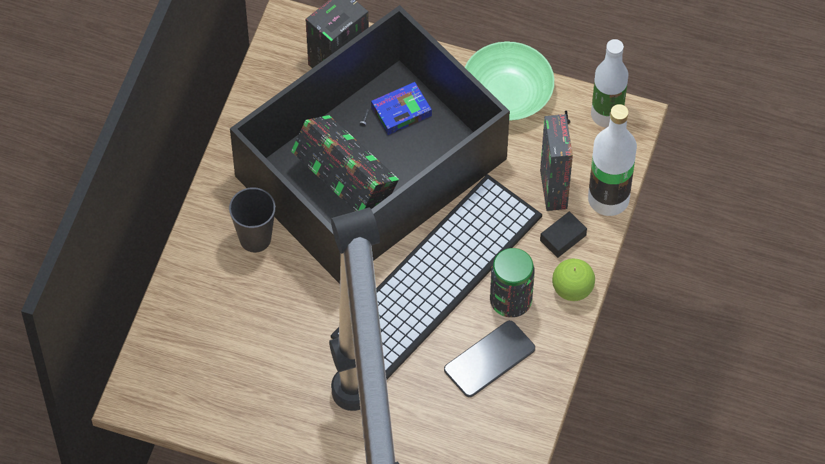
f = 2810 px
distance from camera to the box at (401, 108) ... 5.19 m
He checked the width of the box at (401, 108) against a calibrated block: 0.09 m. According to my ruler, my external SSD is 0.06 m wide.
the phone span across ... 0.07 m
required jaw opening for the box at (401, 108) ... 0.09 m
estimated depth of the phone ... 4.72 m
